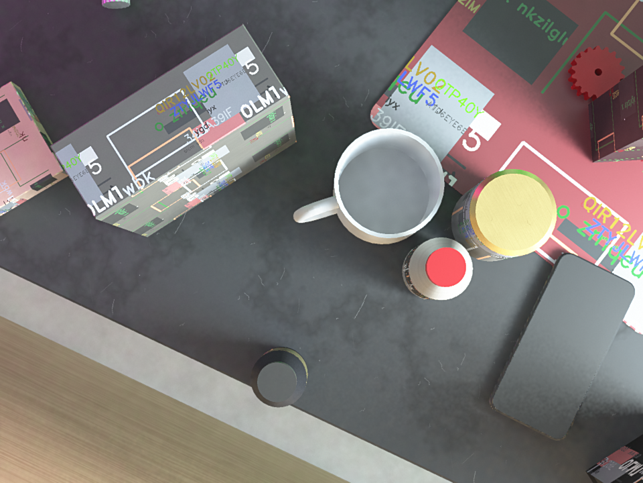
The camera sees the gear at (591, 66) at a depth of 92 cm.
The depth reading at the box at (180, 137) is 72 cm.
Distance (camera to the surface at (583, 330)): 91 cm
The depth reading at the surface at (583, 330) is 91 cm.
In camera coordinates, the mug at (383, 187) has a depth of 92 cm.
